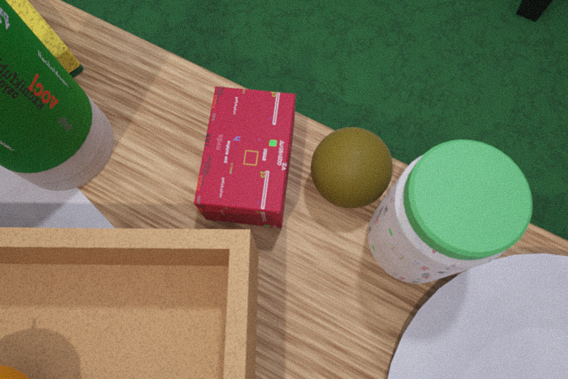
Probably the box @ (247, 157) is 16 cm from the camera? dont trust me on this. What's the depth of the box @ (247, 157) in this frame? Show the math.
True span ~ 9.4 cm
Opposite edges: (236, 222), (252, 90)
Span in pixels = sqrt((252 - 236)**2 + (222 - 90)**2) = 133 px
Focal length ~ 440 px
Distance = focal length * true span / span in pixels = 440 * 9.4 / 133 = 31.1 cm
